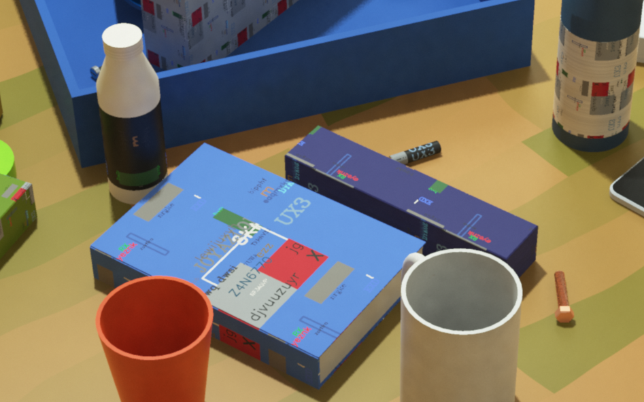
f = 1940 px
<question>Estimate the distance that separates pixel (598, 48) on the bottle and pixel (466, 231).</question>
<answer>0.19 m</answer>
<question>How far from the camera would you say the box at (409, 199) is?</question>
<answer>1.5 m</answer>
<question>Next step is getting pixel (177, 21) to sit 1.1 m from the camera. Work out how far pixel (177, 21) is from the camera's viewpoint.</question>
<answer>1.63 m</answer>
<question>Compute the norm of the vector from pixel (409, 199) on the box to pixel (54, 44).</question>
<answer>0.33 m</answer>
